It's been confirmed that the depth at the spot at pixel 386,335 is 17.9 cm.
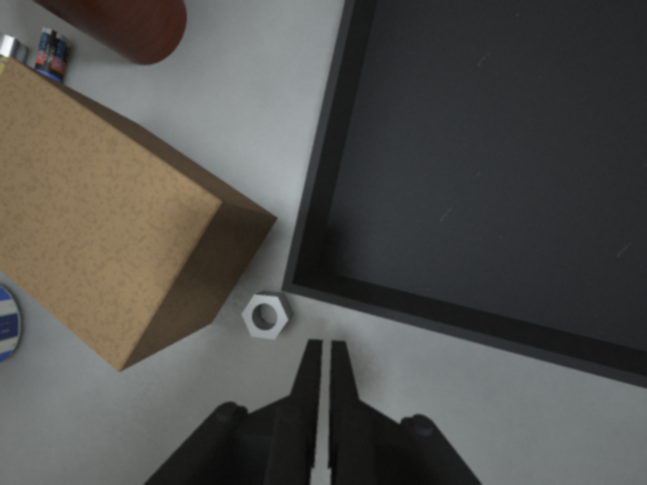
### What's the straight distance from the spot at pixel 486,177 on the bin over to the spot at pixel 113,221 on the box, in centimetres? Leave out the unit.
21.5

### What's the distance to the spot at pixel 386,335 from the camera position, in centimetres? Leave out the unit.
17.9

